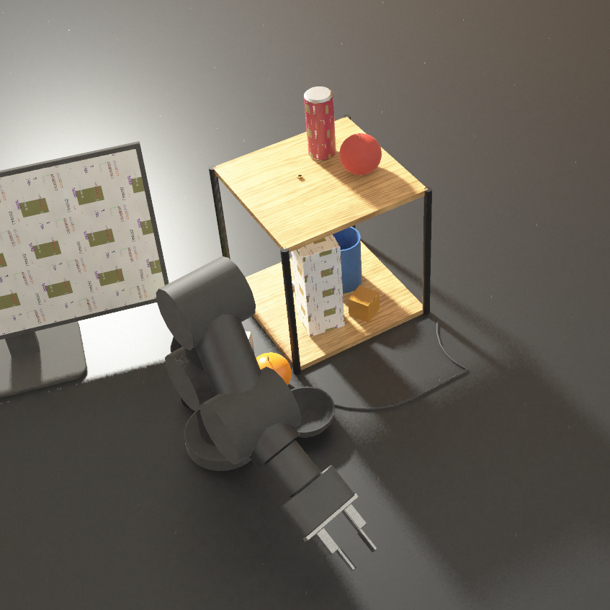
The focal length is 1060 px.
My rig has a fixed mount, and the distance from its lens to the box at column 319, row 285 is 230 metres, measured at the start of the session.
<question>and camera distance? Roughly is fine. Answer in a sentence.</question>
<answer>I think there's been a mix-up: it looks like 2 metres, not 230 metres.</answer>
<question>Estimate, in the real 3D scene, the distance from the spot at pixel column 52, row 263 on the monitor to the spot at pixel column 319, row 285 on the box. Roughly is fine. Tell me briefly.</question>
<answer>0.5 metres</answer>
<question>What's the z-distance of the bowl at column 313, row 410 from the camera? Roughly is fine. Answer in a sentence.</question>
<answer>That's 1.9 metres.</answer>
